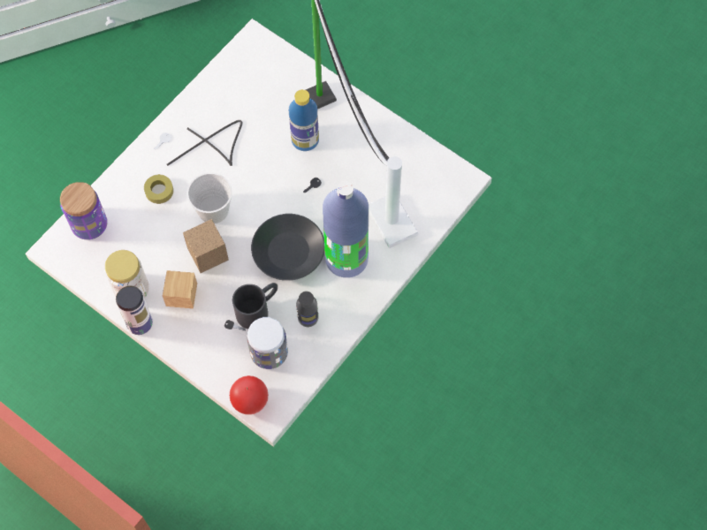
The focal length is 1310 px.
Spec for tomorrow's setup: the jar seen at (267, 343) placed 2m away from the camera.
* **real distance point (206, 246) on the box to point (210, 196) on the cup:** 0.16m.
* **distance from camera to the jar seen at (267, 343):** 2.5m.
